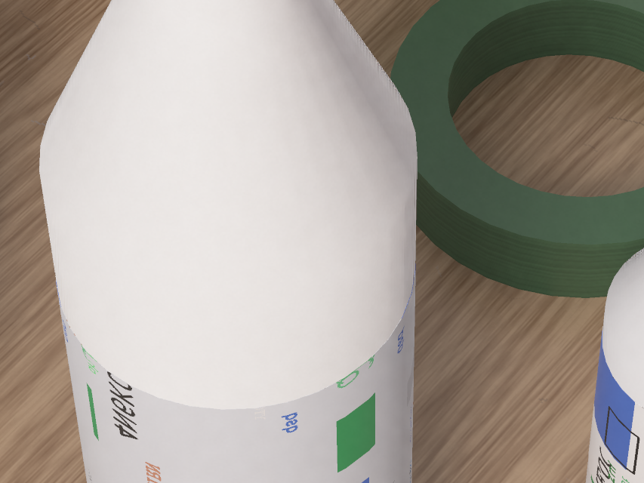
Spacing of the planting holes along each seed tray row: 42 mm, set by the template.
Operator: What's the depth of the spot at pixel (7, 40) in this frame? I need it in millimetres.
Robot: ~805 mm
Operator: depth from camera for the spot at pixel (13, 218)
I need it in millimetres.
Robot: ~761 mm
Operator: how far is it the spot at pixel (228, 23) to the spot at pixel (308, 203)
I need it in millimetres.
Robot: ~42 mm
